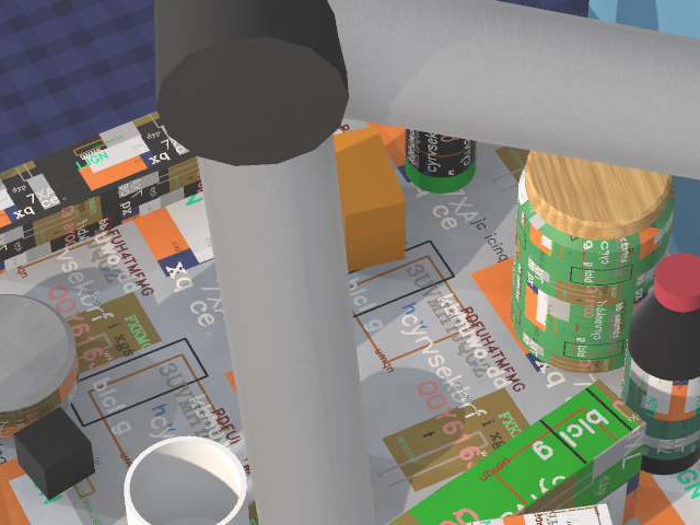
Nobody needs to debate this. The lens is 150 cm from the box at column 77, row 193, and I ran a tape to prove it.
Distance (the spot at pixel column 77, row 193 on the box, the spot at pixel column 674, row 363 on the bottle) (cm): 35.1
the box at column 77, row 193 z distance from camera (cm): 150
